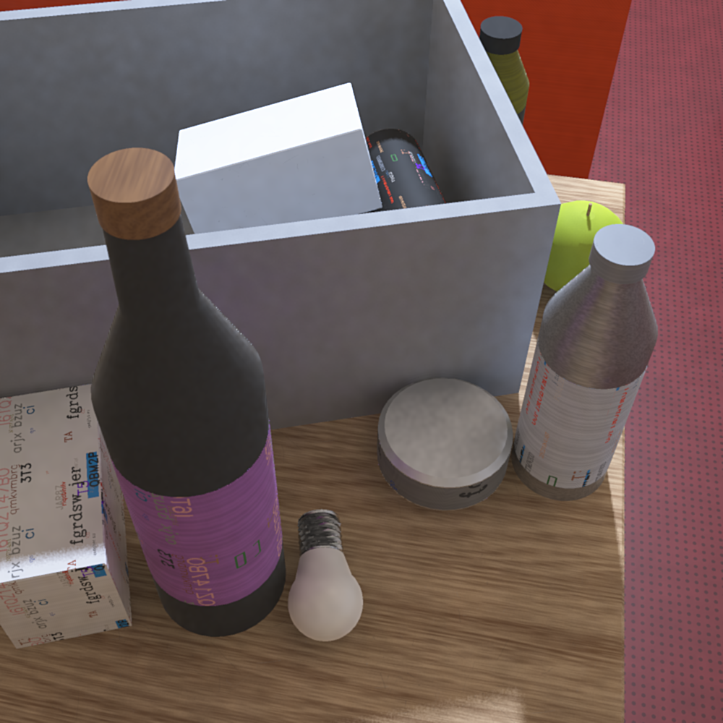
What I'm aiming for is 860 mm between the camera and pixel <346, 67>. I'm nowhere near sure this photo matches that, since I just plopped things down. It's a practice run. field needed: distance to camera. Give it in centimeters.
71.3 cm.
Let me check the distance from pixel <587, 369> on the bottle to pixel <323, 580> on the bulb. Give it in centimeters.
18.2 cm.
